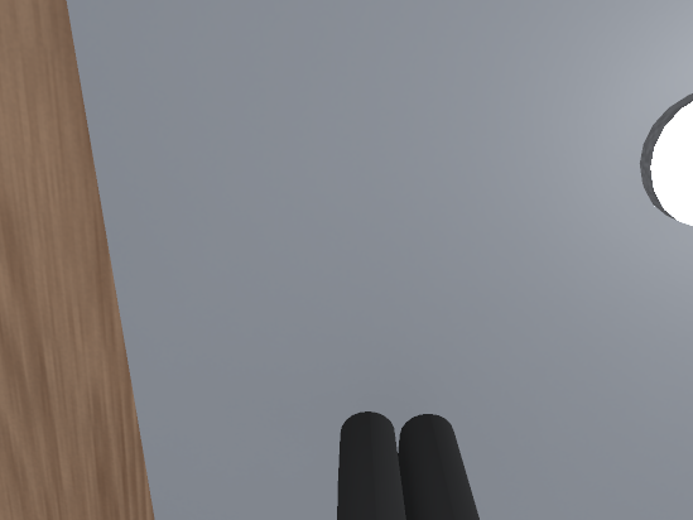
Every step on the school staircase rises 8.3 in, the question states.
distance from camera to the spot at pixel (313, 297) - 3.5 in
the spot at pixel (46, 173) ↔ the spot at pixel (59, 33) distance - 0.8 in
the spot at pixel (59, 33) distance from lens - 3 in
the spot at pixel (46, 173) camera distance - 3.2 in
